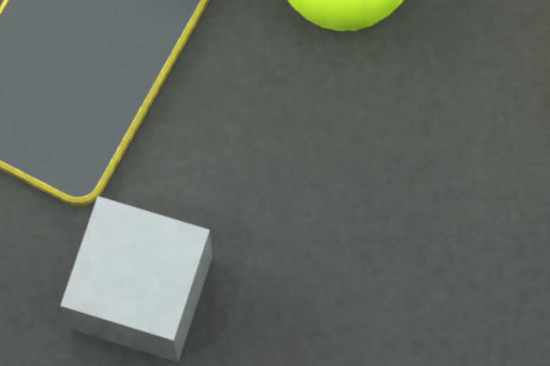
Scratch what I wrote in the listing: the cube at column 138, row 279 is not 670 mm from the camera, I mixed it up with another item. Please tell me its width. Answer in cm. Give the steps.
Depth ≈ 83.5 cm
Opposite edges: (76, 258), (198, 298)
Size in pixels = √((198 − 76)² + (298 − 258)²) = 128 px
Focal length ≈ 2060 px
True size = depth × size in pixels / focal length = 83.5 × 128 / 2060 = 5.2 cm
